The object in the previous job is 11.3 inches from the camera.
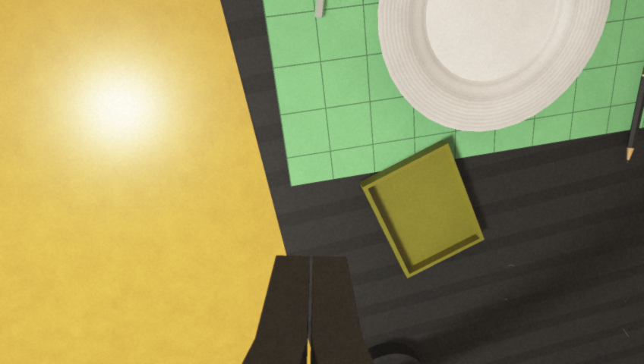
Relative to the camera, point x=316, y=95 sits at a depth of 15.4 inches.
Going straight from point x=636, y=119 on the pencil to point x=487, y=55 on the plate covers 7.3 inches.
